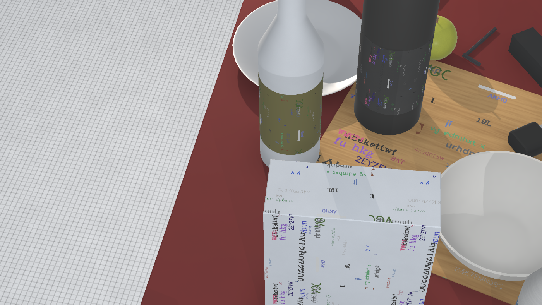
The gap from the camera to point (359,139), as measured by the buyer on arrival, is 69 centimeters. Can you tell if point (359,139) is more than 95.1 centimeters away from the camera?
No.
